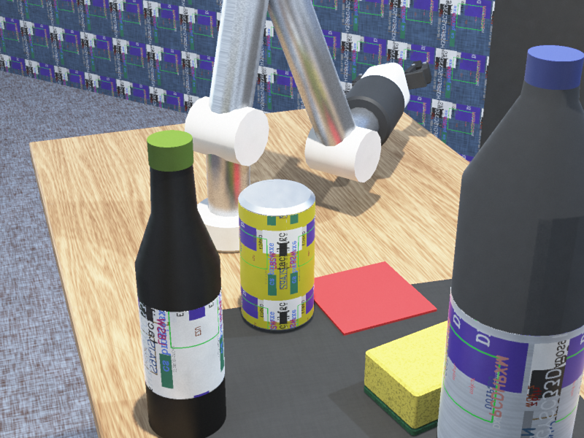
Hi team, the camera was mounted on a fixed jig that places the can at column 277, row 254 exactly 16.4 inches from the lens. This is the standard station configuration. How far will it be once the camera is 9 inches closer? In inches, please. Going by the figure you gave, it's 7.4 inches.
